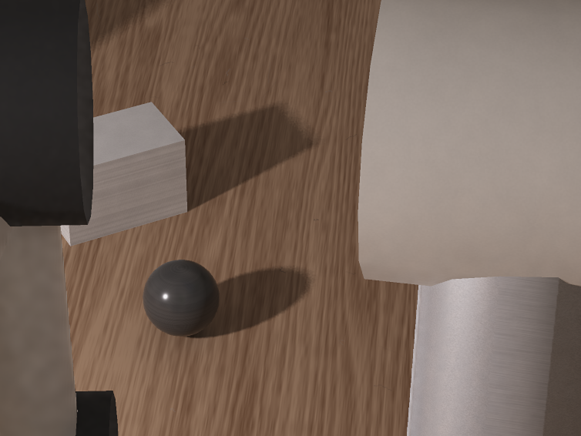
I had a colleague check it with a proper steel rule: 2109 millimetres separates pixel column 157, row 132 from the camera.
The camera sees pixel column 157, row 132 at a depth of 2109 millimetres.
